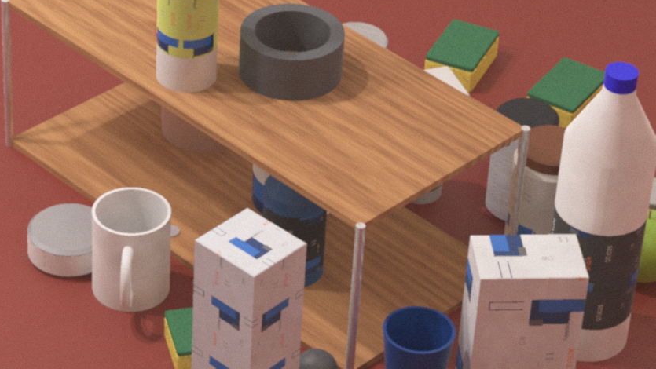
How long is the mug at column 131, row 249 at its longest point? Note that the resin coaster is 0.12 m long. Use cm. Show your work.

Distance from the camera ≈ 224.0 cm
Opposite edges: (131, 188), (131, 311)
Size in the image = 311 - 188 = 123 px
Focal length ≈ 2270 px
Physical size = distance from the camera × size in the image / focal length = 224.0 × 123 / 2270 = 12.1 cm
